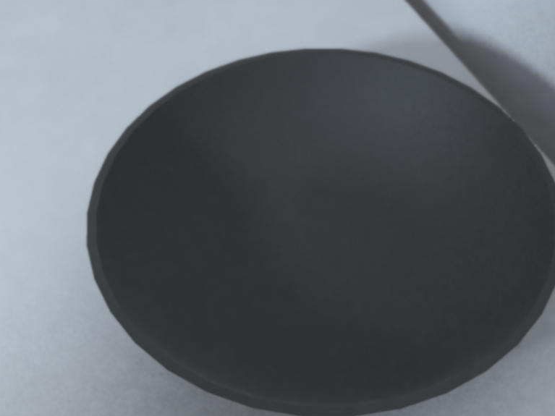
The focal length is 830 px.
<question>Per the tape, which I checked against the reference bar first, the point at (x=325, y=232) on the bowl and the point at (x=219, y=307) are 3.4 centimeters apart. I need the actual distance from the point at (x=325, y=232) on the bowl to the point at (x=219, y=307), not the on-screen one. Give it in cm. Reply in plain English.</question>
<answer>3.4 centimeters</answer>
